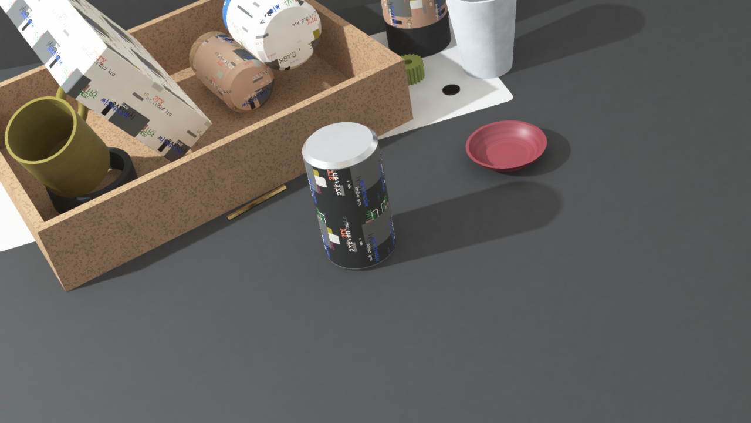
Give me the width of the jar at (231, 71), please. approximately 60 mm
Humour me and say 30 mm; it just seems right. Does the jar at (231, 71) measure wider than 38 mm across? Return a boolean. true
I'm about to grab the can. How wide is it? approximately 64 mm
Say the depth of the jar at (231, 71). approximately 1089 mm
